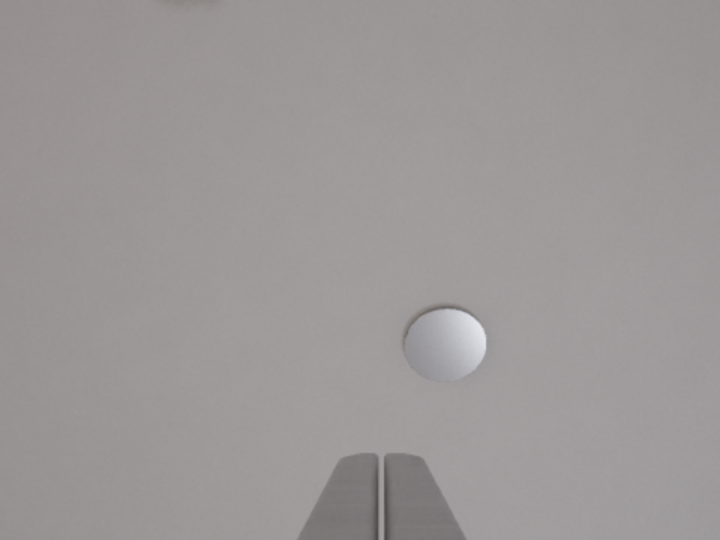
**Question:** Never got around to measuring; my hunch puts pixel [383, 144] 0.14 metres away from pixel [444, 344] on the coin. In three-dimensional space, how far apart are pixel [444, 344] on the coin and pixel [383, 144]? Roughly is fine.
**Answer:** 0.06 metres

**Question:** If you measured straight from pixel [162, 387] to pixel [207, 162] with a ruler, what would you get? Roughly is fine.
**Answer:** 0.07 metres

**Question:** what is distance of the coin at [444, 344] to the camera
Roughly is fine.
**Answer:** 0.21 metres

